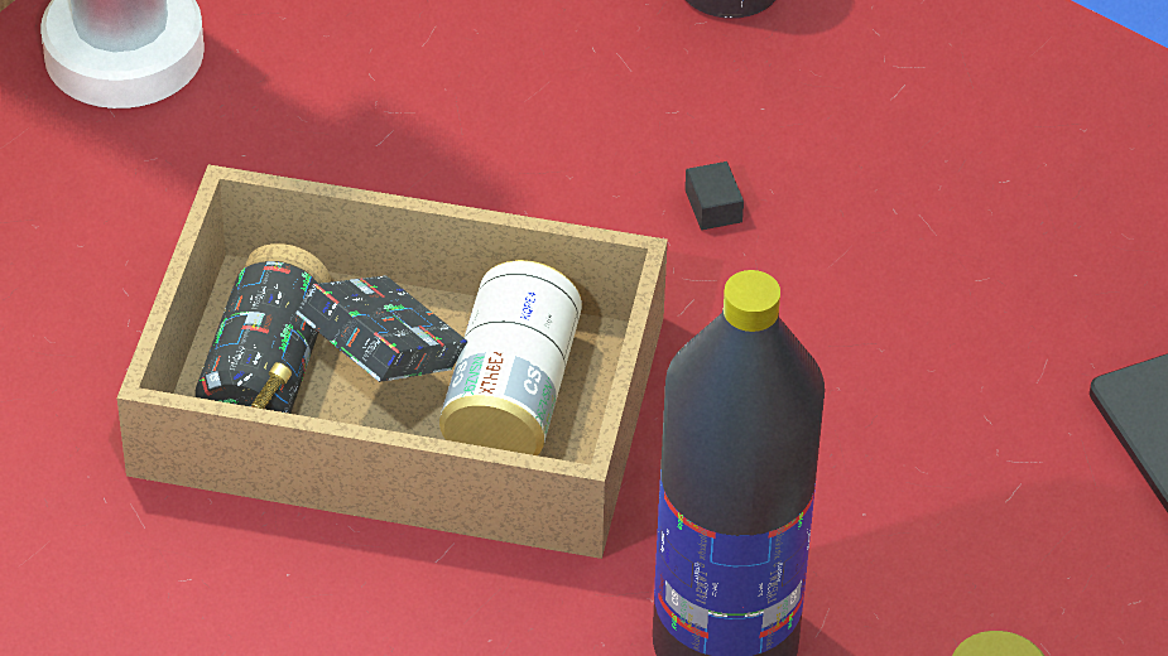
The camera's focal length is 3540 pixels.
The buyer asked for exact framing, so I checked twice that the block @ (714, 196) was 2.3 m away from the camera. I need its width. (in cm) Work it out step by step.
Depth = 230.0 cm, as given
Edges: (689, 200), (739, 190)
Span in the image = √((739 - 689)² + (200 - 190)²) = 51 px
Physical span = depth × span in the image / focal length = 230.0 × 51 / 3540 = 3.3 cm
